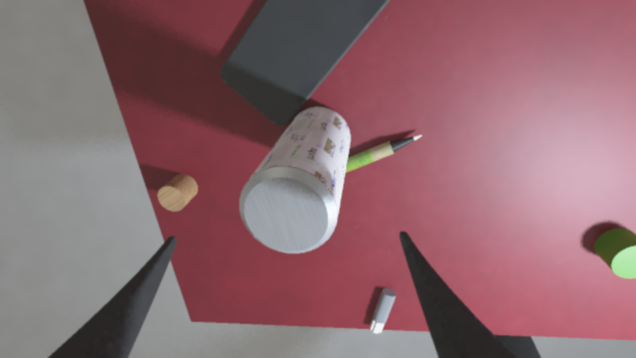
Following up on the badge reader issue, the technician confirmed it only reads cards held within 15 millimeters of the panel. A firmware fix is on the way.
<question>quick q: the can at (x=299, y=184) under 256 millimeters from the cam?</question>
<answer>yes</answer>
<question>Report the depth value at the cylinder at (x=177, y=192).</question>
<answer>314 millimeters.</answer>
